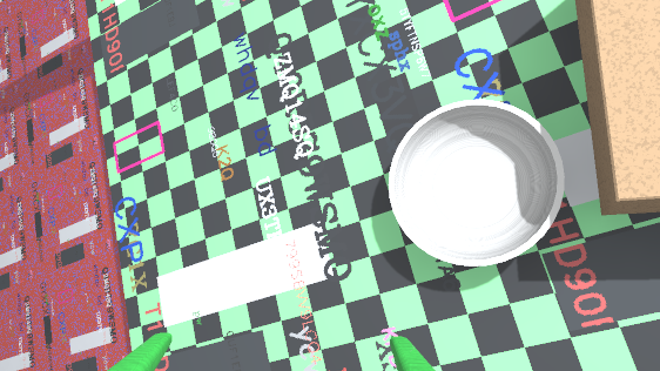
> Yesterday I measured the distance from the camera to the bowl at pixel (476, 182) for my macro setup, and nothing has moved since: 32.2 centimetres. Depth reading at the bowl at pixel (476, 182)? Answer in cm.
32.2 cm.
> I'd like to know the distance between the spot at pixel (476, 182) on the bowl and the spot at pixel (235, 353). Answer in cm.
22.2 cm.
